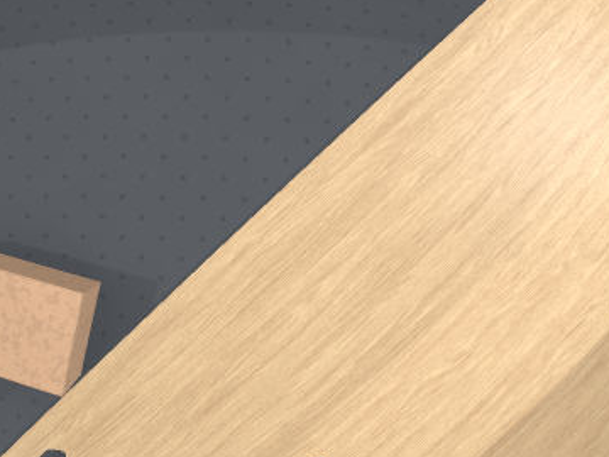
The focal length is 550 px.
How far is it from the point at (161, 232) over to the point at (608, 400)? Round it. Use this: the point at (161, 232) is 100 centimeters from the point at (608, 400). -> 100 centimeters
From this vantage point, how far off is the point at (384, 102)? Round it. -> approx. 81 centimeters
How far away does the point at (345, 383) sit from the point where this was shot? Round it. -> approx. 83 centimeters
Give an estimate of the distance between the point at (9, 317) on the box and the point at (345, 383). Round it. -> approx. 72 centimeters
